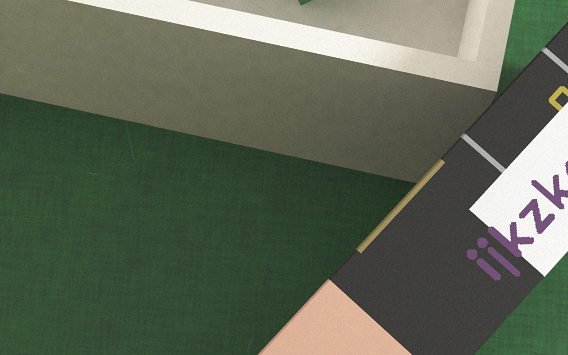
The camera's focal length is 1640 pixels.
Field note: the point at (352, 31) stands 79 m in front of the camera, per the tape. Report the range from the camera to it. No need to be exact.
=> It looks closer to 79 cm, so I'd double-check that 79 m.
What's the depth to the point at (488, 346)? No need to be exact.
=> ~76 cm
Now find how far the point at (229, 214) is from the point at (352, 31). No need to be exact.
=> ~11 cm
